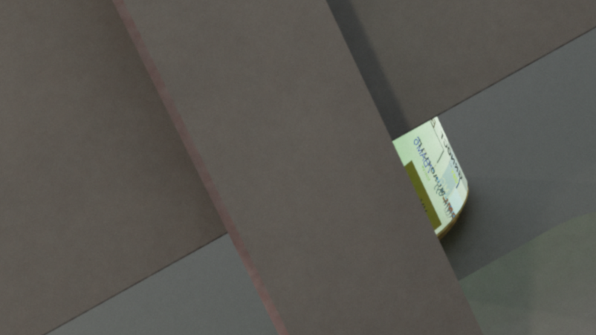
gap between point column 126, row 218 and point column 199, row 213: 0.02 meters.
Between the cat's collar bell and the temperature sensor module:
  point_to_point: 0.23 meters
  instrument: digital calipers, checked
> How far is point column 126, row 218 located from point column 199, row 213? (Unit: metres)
0.02 meters
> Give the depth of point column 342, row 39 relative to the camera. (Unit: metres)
1.04 meters
